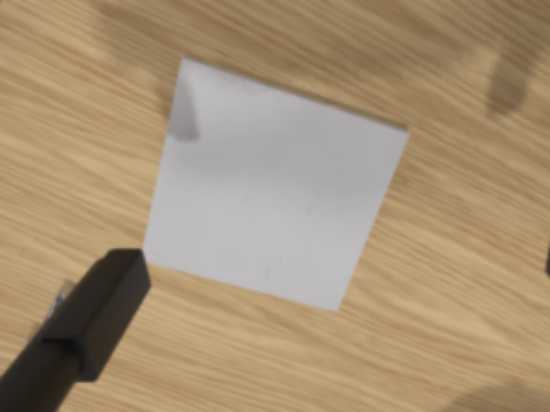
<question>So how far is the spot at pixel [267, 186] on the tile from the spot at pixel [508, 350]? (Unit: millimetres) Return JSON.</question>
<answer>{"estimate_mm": 140}</answer>
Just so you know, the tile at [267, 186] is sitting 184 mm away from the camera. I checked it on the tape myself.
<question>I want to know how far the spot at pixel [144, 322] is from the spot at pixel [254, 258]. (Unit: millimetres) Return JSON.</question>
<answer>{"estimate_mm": 63}</answer>
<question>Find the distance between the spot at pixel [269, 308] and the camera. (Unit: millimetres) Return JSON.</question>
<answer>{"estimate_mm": 215}</answer>
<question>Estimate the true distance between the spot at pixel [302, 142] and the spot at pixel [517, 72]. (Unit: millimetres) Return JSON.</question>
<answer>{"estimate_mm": 81}</answer>
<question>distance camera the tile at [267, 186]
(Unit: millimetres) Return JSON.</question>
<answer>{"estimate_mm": 184}</answer>
